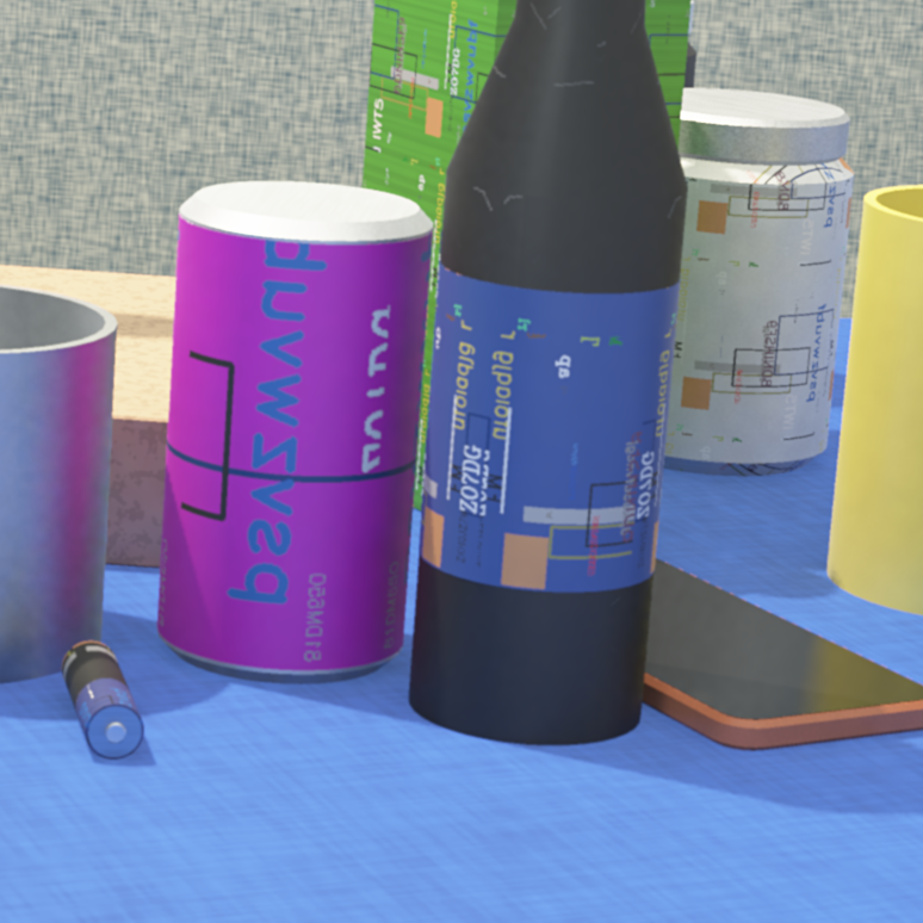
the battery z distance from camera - 82 cm
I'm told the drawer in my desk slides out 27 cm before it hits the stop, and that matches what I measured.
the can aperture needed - 6 cm
